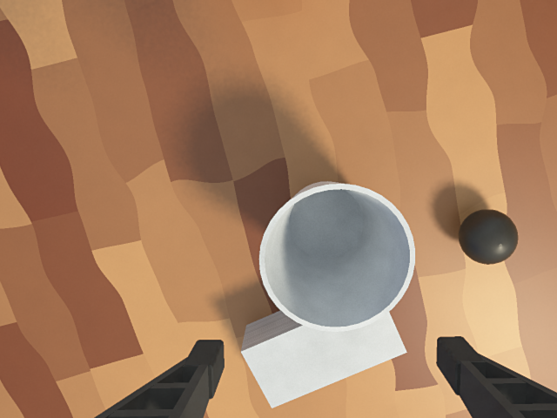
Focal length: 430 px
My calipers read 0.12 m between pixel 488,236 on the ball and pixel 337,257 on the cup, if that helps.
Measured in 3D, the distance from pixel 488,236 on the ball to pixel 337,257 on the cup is 0.12 m.
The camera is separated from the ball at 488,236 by 0.315 m.
